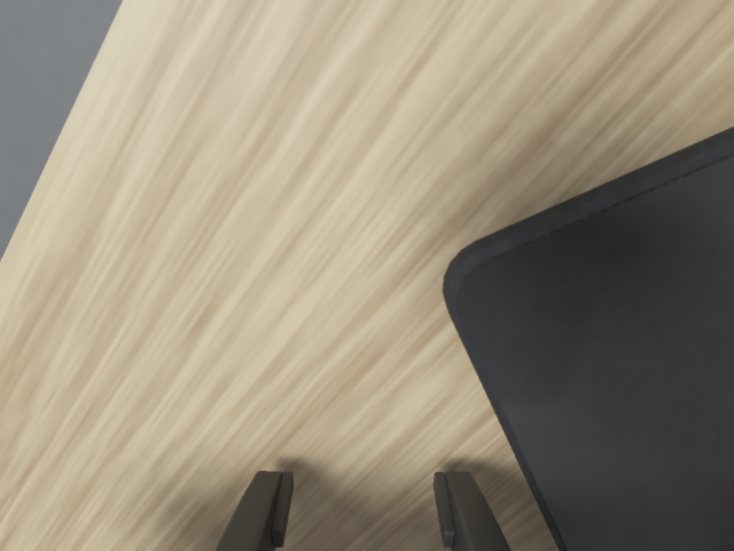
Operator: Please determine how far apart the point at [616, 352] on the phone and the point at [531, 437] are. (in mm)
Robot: Approximately 25 mm.
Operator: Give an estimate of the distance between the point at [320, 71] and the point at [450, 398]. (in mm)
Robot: Estimated: 73 mm.
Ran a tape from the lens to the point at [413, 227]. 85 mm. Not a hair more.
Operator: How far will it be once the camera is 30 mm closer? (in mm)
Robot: It works out to 55 mm.
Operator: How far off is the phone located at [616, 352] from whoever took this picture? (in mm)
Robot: The depth is 86 mm.
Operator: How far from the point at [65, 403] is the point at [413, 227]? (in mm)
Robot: Straight line: 89 mm.
